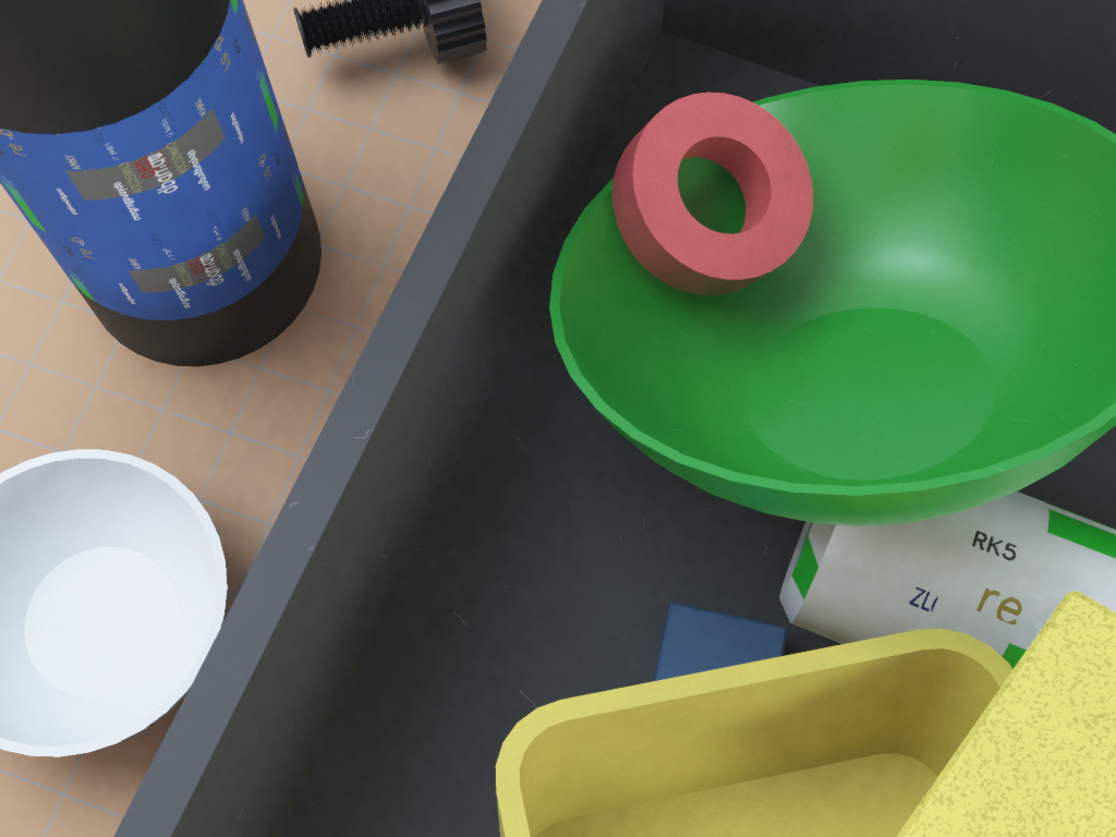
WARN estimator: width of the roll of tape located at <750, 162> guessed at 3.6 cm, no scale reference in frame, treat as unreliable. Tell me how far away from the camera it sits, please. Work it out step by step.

Real size: about 6.5 cm
Endpoints: (643, 265), (783, 125)
Size in pixels = sqrt((783 - 643)^2 + (265 - 125)^2) = 198 px
Focal length: about 1440 px
Distance from the camera = focal length * real size / size in pixels = 1440 * 6.5 / 198 = 47.3 cm
